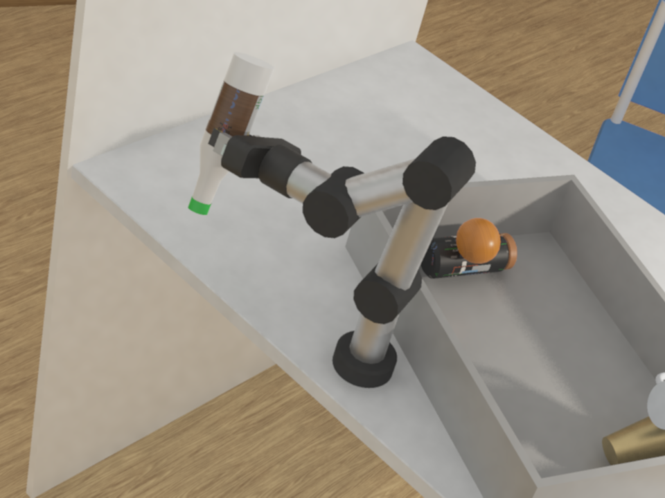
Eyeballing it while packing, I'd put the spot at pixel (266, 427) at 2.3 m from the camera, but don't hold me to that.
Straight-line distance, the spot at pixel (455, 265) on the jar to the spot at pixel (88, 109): 0.64 m.
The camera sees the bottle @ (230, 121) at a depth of 1.79 m.
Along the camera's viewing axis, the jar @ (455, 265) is 2.07 m out.
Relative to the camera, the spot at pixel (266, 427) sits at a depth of 2.95 m.
